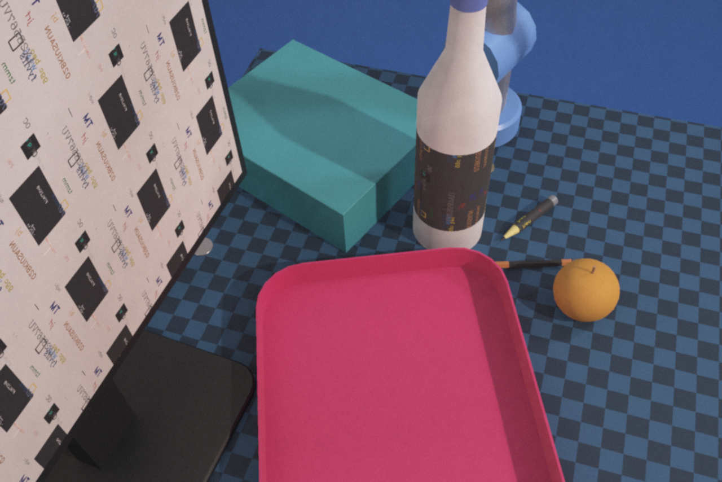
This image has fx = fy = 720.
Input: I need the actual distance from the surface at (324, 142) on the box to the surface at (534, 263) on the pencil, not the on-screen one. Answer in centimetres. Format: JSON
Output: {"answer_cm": 26.2}
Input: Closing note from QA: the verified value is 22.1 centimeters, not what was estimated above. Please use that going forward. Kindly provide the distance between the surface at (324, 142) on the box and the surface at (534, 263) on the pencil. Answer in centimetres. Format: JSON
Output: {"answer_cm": 22.1}
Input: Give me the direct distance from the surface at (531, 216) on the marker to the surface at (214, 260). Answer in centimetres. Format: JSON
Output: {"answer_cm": 29.5}
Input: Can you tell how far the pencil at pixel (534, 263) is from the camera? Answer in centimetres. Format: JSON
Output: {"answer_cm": 63.5}
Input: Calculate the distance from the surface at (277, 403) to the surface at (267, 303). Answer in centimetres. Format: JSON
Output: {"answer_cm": 9.2}
